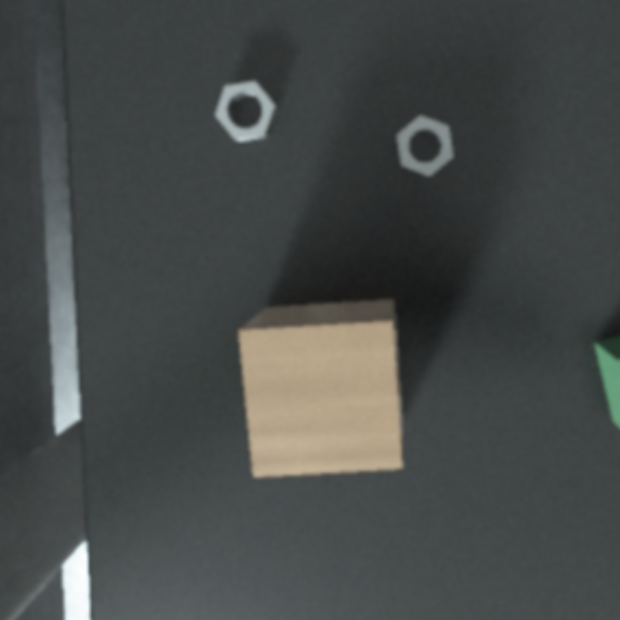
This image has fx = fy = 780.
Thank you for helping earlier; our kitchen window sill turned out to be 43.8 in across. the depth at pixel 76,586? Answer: It's about 36.6 in away.
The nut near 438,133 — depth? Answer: 7.5 in.
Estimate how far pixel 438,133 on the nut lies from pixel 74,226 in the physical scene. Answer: Around 3.8 in, point to point.
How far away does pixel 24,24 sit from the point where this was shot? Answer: Approximately 32.1 in.
